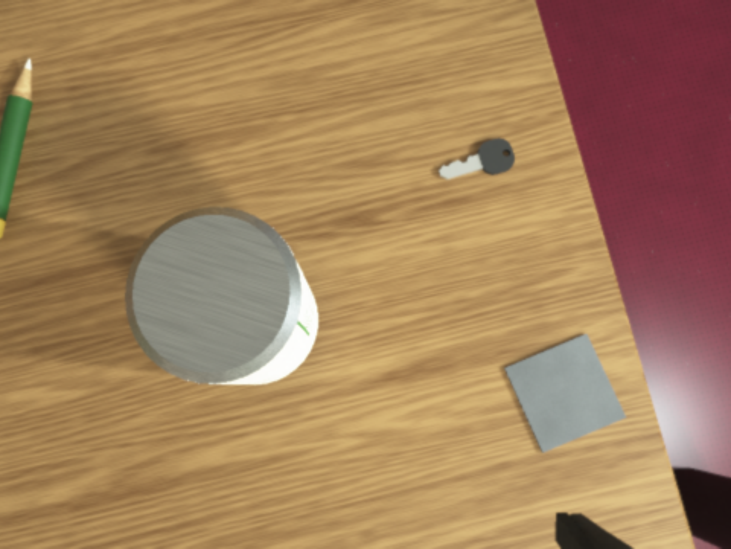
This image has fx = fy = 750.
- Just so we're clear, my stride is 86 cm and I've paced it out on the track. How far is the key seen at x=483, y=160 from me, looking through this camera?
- 40.1 cm.
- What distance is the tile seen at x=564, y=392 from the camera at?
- 38.5 cm.
